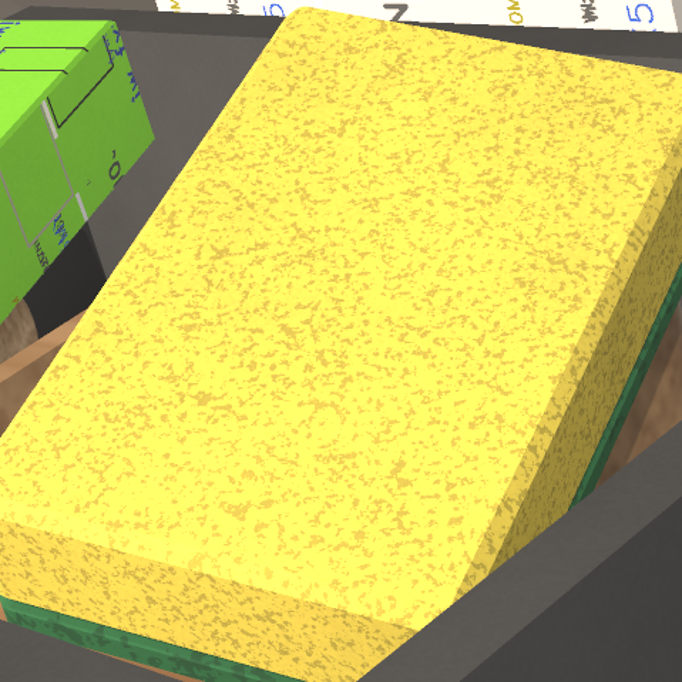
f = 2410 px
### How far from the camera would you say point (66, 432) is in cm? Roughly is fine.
around 33cm

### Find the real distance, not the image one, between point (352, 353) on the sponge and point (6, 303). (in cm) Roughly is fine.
around 13cm

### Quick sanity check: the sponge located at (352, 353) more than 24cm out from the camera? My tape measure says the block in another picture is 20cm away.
yes

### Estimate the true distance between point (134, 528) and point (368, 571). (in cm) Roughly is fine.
around 3cm

